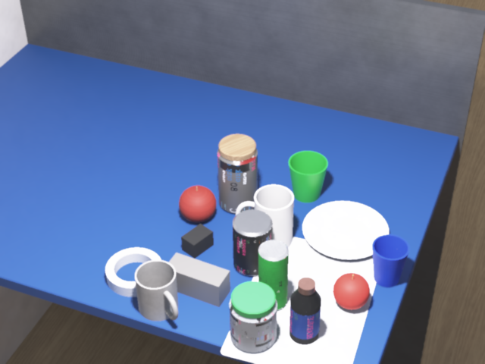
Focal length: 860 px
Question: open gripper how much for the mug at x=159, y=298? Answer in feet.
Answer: 0.2 feet

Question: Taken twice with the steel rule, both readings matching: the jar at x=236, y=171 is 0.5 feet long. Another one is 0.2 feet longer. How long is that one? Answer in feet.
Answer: 0.7 feet

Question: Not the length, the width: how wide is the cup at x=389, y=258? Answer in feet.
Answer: 0.2 feet

